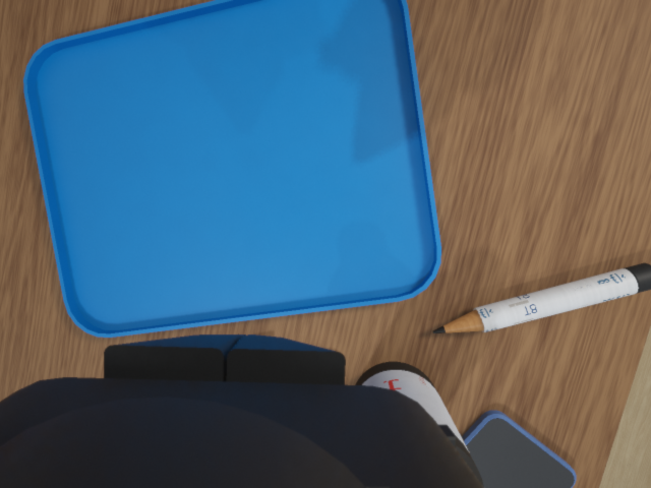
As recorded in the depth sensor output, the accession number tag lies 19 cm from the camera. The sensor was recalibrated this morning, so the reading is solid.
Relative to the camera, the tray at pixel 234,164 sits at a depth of 26 cm.
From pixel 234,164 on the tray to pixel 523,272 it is 20 cm.
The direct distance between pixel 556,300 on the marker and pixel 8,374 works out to 39 cm.
